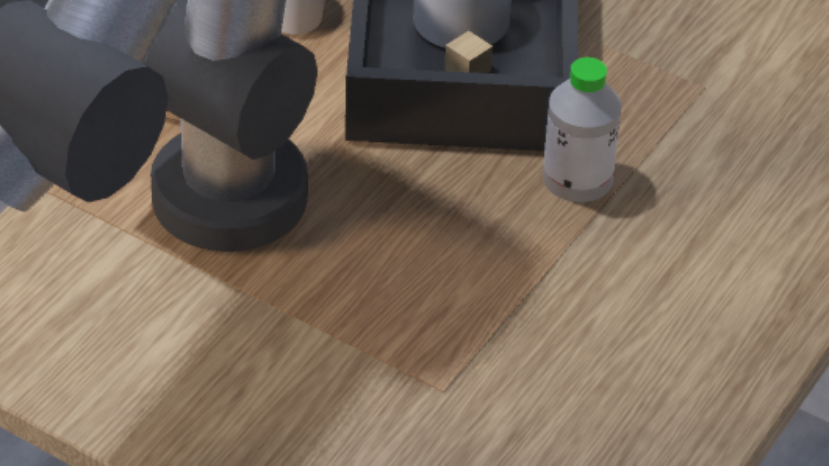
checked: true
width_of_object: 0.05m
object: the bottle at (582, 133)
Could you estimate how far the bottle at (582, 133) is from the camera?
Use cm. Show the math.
Real size = 5.0 cm (as stated)
Opposite edges: (548, 126), (617, 132)
Size in pixels = sqrt((617 - 548)^2 + (132 - 126)^2) = 69 px
Focal length: about 2470 px
Depth = focal length * real size / size in pixels = 2470 * 5.0 / 69 = 179.0 cm
